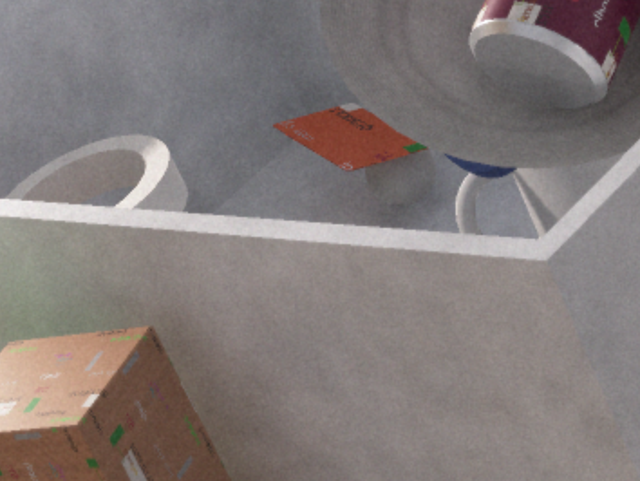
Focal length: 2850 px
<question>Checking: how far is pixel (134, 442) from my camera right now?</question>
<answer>~1165 millimeters</answer>
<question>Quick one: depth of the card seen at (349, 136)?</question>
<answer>~1600 millimeters</answer>
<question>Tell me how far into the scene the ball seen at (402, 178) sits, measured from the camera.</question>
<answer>~1584 millimeters</answer>
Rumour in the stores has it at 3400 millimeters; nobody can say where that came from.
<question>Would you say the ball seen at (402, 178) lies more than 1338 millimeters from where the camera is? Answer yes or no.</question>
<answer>Yes</answer>
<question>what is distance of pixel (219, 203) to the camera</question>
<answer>~1706 millimeters</answer>
